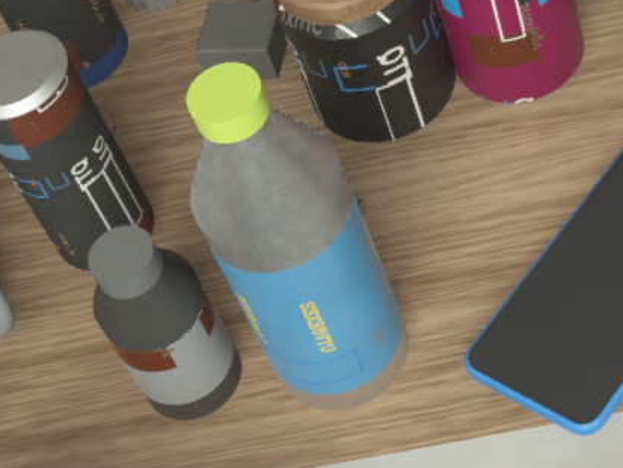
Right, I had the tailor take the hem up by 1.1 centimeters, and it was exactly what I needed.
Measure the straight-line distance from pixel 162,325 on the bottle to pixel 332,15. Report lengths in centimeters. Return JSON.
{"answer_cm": 16.7}
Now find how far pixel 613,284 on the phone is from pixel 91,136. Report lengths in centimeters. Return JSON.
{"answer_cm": 25.1}
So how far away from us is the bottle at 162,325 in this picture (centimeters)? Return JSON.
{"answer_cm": 78.4}
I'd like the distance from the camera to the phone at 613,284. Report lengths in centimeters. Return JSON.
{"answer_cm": 81.8}
